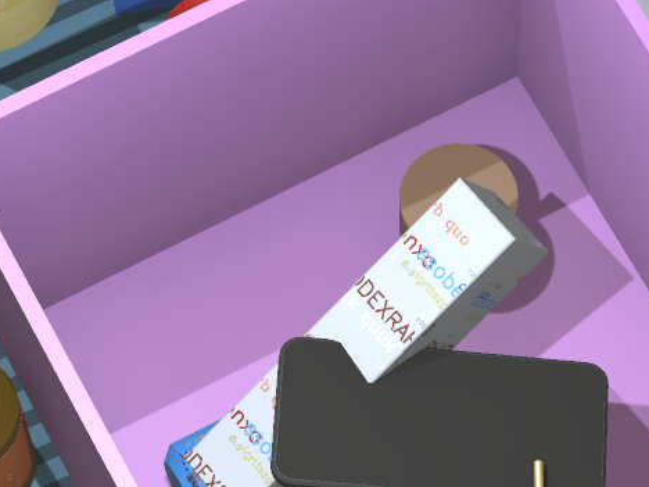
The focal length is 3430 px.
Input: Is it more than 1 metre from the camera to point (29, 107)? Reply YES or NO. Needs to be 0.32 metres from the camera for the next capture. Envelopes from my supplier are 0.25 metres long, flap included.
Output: YES
